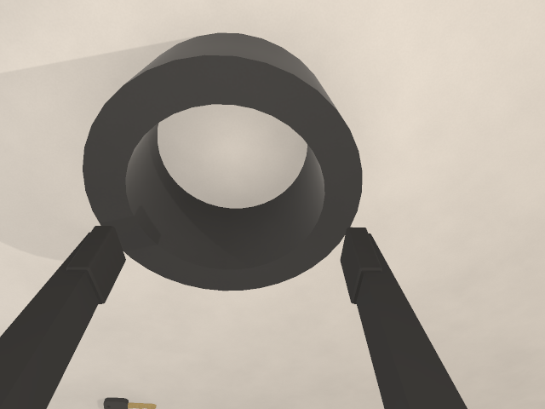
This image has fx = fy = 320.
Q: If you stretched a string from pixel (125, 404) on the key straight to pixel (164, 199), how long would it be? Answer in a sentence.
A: The 3D distance between pixel (125, 404) on the key and pixel (164, 199) comes to 261 mm.
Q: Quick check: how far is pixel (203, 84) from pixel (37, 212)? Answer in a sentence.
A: The distance from pixel (203, 84) to pixel (37, 212) is 144 mm.
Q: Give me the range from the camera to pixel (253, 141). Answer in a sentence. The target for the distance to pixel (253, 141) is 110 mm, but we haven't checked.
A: Pixel (253, 141) is at a depth of 163 mm.
